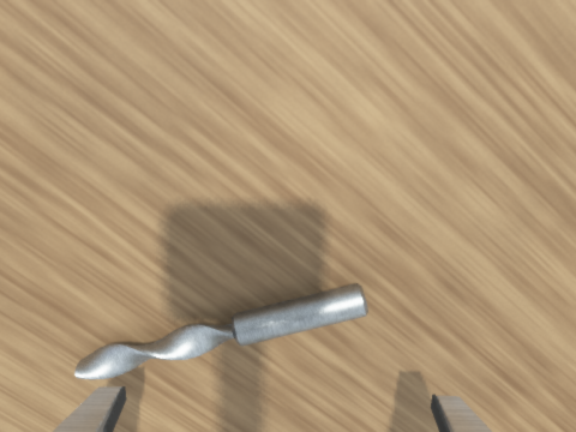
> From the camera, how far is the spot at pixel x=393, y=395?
roughly 7.4 inches
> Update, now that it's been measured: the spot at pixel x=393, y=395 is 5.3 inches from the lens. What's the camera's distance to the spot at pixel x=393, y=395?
5.3 inches
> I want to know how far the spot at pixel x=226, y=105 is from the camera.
roughly 4.2 inches
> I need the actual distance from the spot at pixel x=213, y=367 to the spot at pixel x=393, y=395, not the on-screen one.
roughly 1.8 inches
